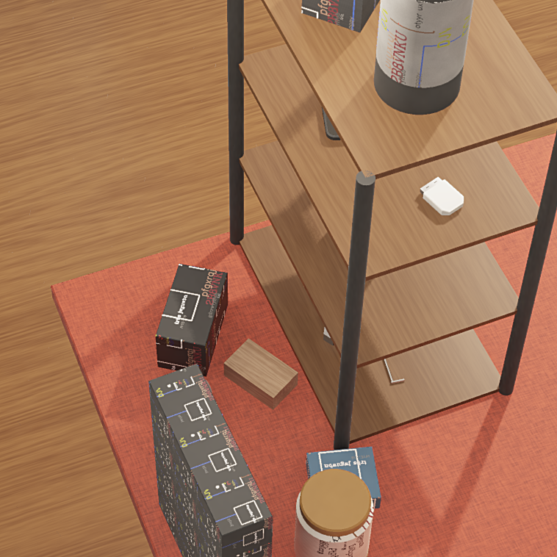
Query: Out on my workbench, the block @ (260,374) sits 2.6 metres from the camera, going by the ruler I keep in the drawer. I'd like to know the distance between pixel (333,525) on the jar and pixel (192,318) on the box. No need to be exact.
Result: 0.4 metres
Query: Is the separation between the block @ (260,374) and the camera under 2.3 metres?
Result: no
